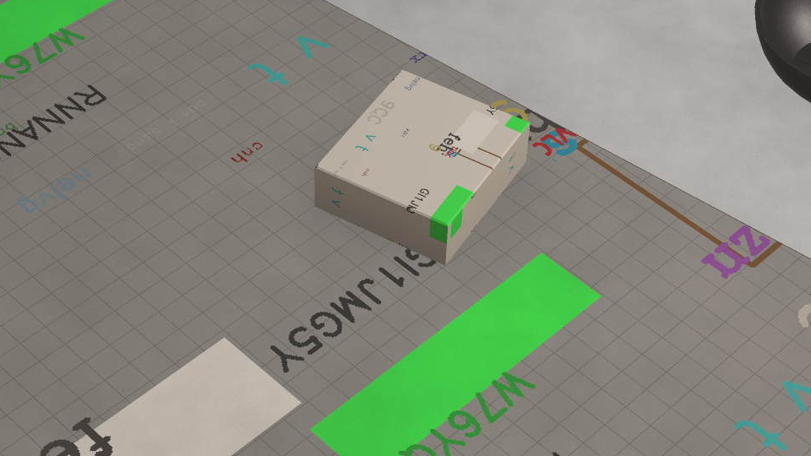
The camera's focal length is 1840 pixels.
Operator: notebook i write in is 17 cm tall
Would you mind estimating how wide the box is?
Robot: 8 cm
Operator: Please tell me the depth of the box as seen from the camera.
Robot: 88 cm
